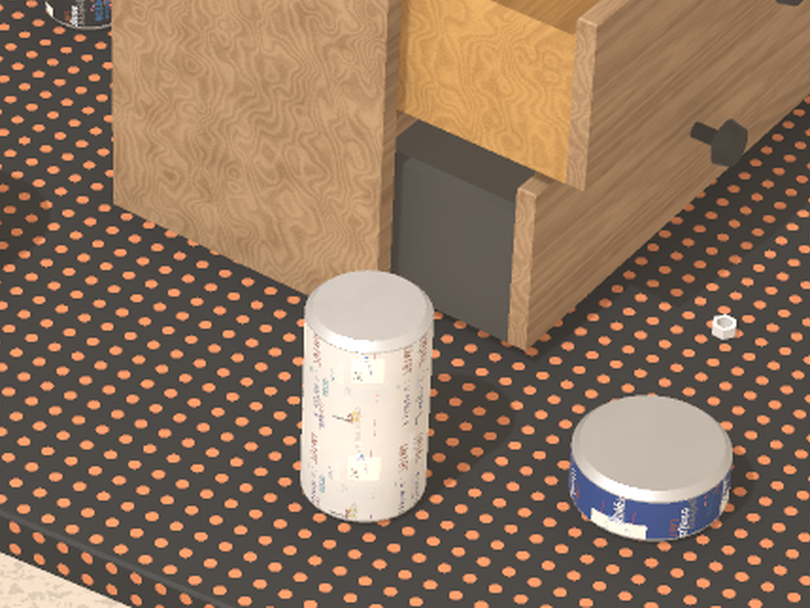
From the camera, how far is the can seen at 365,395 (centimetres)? 210 cm
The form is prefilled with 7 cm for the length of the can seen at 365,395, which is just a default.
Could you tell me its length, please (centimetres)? 13 cm
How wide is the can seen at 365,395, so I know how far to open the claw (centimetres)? 7 cm
